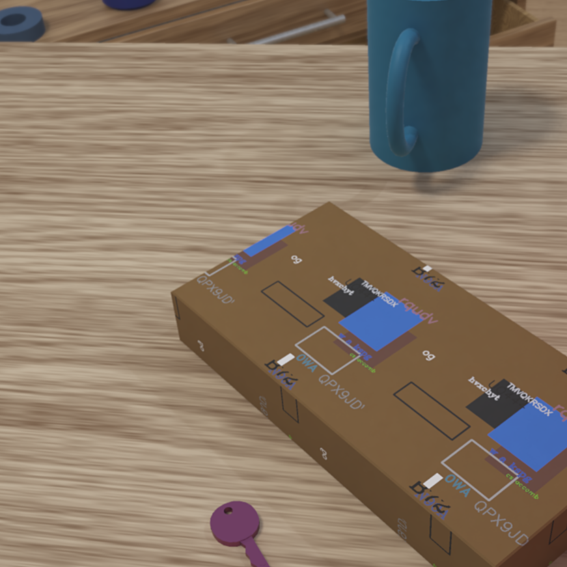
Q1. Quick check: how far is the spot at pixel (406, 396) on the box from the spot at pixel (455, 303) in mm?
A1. Measured point to point, the spot at pixel (406, 396) on the box and the spot at pixel (455, 303) are 65 millimetres apart.

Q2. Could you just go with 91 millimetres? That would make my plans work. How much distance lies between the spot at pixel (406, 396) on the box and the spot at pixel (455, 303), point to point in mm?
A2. Between the spot at pixel (406, 396) on the box and the spot at pixel (455, 303), the distance is 65 millimetres.

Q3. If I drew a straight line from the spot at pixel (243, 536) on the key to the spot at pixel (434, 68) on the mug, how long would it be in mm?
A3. The distance from the spot at pixel (243, 536) on the key to the spot at pixel (434, 68) on the mug is 294 millimetres.

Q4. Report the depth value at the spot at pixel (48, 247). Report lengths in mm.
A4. Measured from the camera, the spot at pixel (48, 247) is 618 millimetres away.

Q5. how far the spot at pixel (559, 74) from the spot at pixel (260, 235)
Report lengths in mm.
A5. From the spot at pixel (559, 74) to the spot at pixel (260, 235) it is 257 millimetres.

